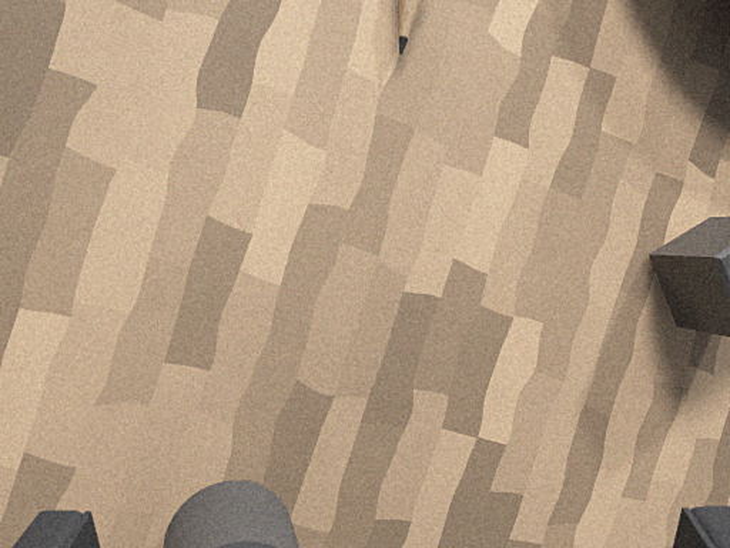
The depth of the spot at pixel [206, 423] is 14.5 cm.
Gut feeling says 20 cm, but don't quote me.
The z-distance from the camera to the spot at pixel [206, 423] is 14.5 cm.
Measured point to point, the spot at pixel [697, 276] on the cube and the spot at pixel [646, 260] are 1.8 cm apart.
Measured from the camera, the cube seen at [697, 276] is 16.3 cm away.
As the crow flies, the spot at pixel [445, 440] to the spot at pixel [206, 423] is 6.6 cm.
